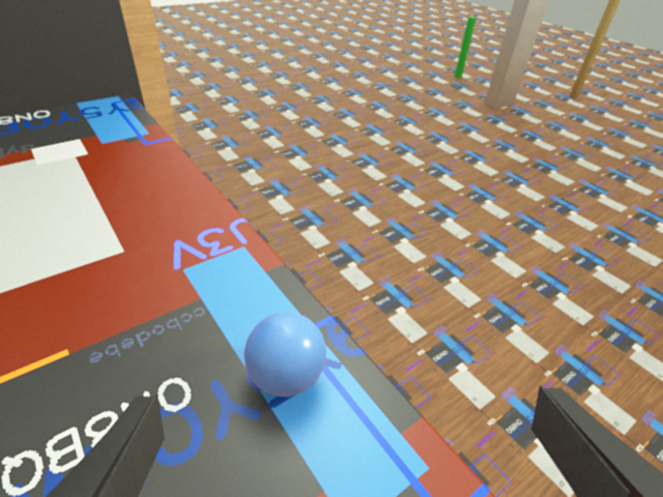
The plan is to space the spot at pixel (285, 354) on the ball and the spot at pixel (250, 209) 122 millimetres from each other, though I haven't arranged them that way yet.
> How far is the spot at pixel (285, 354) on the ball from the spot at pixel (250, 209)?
Approximately 1333 millimetres.
